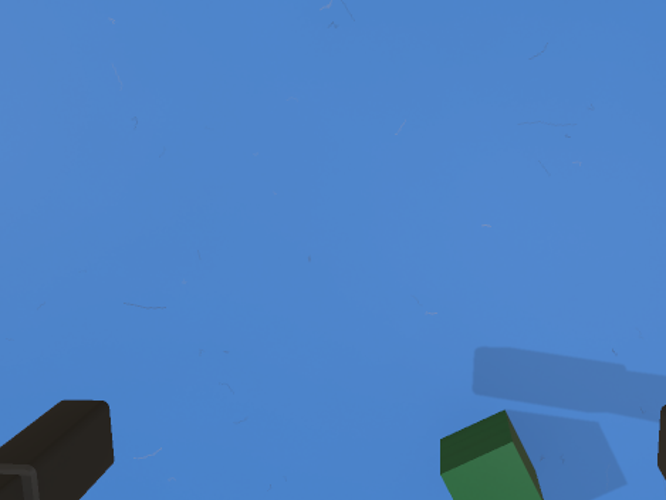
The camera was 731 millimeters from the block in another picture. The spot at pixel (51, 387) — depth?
187 millimeters

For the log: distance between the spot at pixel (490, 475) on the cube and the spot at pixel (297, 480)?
53 millimeters

